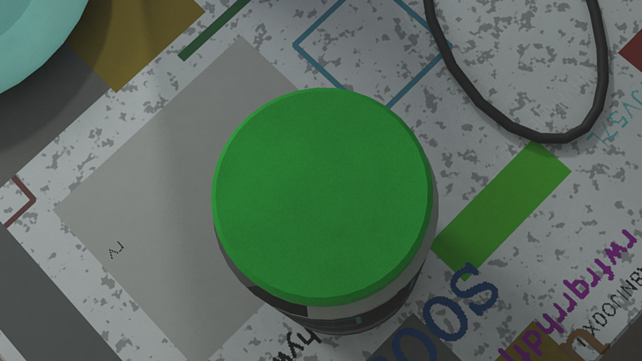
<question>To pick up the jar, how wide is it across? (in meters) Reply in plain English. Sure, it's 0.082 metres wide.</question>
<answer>The true width of the jar is 0.082 m.</answer>
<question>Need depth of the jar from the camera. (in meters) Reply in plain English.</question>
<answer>In camera coordinates, the jar has a depth of 0.258 m.</answer>
